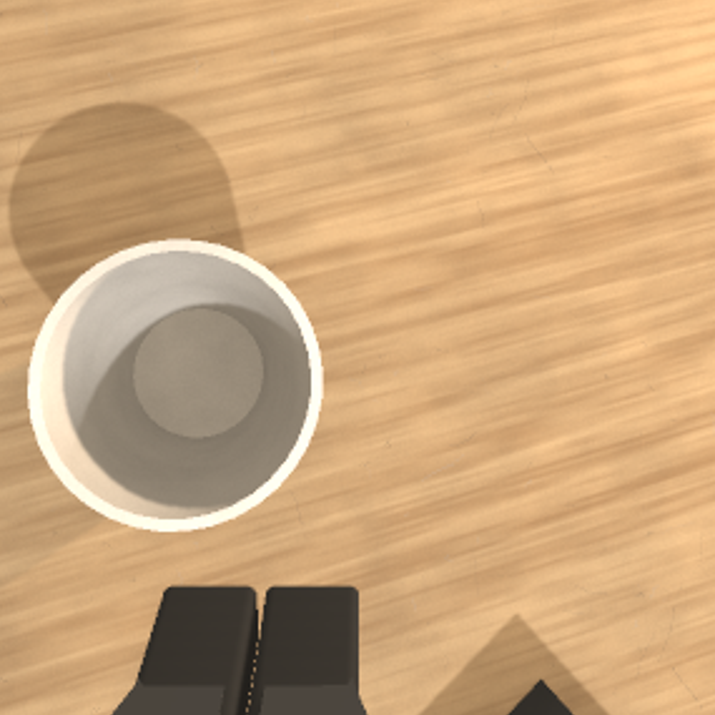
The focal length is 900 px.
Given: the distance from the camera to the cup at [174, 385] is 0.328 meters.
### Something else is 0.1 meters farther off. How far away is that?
0.428 meters

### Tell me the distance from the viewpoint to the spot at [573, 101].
about 0.349 meters

